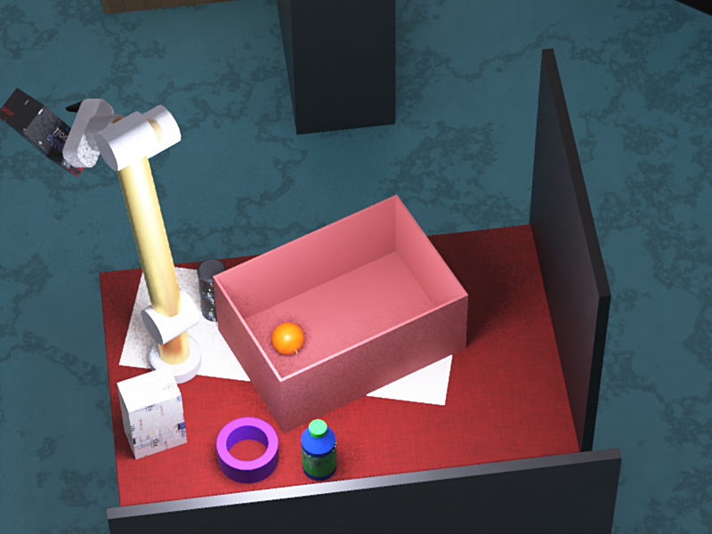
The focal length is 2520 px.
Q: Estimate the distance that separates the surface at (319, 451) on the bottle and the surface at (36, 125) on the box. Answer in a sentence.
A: The direct distance between the surface at (319, 451) on the bottle and the surface at (36, 125) on the box works out to 76 centimeters.
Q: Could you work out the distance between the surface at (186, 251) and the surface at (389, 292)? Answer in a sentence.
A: Measured point to point, the surface at (186, 251) and the surface at (389, 292) are 115 centimeters apart.
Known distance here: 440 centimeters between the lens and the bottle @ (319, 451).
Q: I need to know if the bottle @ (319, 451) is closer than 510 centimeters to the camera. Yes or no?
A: Yes.
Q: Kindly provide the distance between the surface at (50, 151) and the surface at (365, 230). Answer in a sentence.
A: The direct distance between the surface at (50, 151) and the surface at (365, 230) works out to 60 centimeters.
